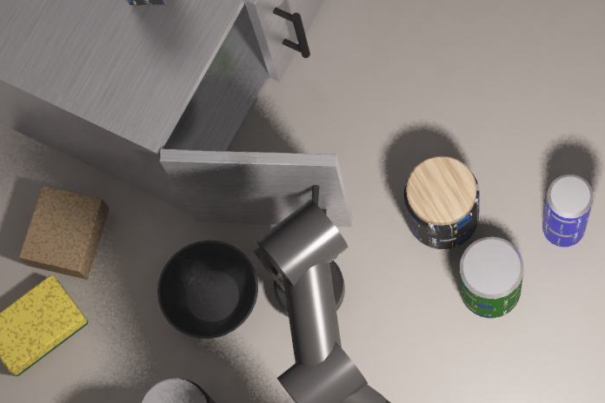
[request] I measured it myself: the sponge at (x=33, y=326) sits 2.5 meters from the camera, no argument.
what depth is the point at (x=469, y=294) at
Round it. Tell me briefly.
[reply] The depth is 2.4 meters.
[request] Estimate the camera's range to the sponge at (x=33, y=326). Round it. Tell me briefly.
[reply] The camera is 2.5 meters from the sponge at (x=33, y=326).
